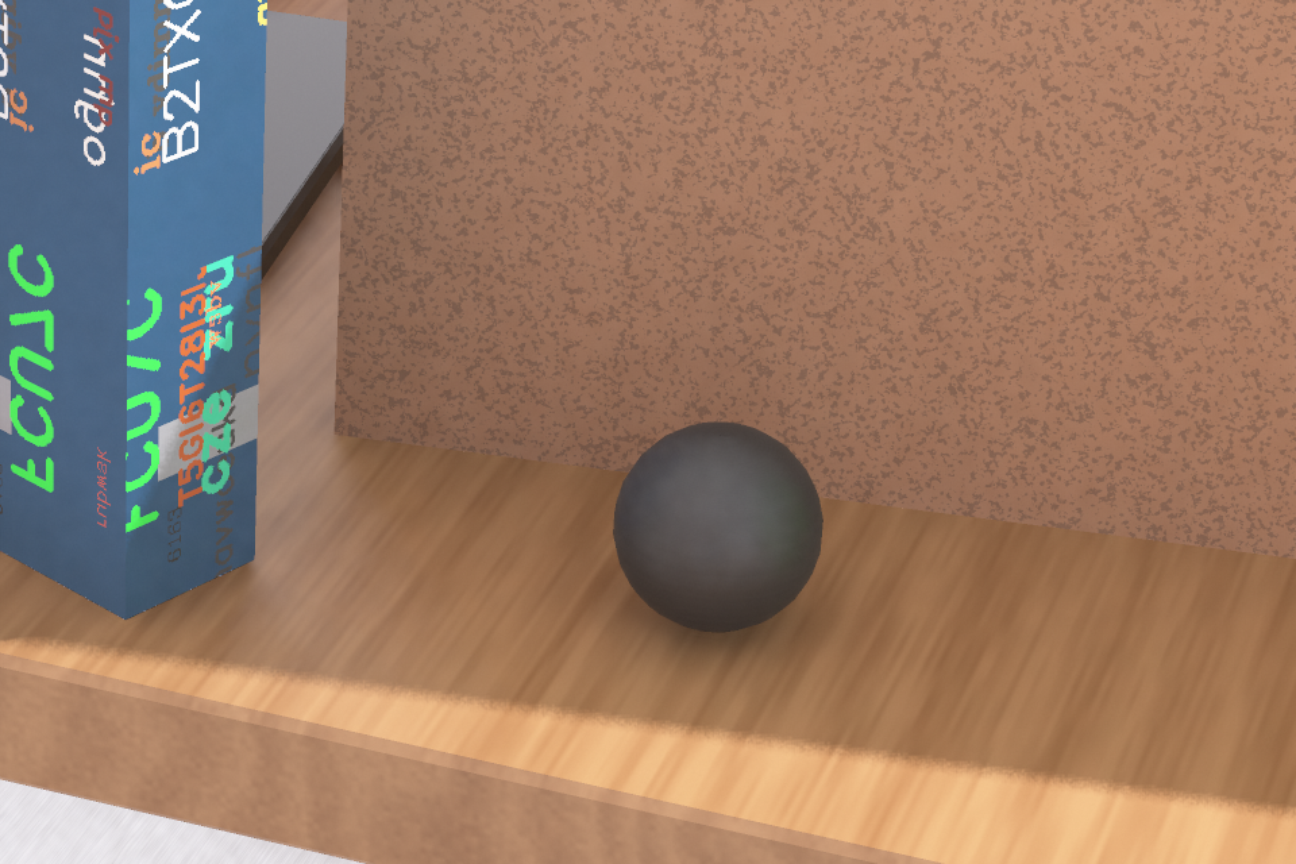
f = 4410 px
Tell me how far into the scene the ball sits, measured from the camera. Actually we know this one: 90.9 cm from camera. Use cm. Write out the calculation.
Distance = 90.9 cm, as given
No estimate is needed, so the answer is 90.9 cm.
